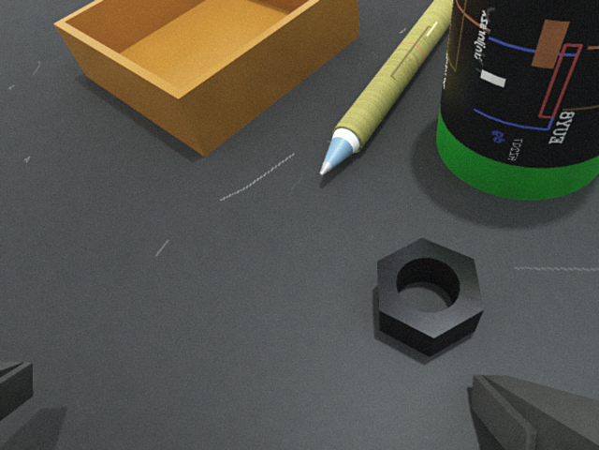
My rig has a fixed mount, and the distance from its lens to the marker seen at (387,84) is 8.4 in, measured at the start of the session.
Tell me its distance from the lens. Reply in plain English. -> The camera is separated from the marker seen at (387,84) by 8.4 in.
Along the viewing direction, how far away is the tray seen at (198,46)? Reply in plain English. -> The camera depth at the tray seen at (198,46) is 11.1 in.
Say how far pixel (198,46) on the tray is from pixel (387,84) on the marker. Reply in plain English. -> Pixel (198,46) on the tray and pixel (387,84) on the marker are 5.4 in apart.
